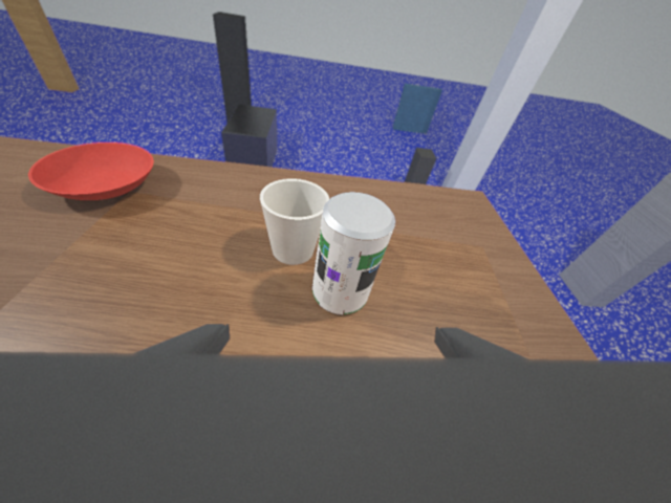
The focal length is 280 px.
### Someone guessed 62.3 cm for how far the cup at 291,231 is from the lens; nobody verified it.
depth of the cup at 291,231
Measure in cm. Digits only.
30.5

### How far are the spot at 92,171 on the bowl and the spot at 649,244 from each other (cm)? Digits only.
168.2

